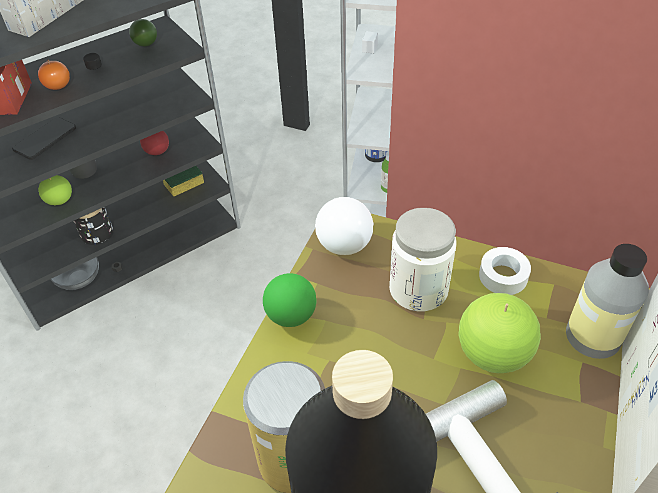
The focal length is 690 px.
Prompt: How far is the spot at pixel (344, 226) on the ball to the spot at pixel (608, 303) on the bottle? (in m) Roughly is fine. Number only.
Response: 0.28

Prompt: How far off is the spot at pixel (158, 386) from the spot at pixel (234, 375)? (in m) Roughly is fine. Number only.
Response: 1.11

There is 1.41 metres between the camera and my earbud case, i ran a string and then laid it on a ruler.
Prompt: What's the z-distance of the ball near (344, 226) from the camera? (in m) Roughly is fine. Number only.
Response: 0.75

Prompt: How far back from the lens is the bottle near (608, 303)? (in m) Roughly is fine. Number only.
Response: 0.63

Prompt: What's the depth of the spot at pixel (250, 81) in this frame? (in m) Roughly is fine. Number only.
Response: 2.6

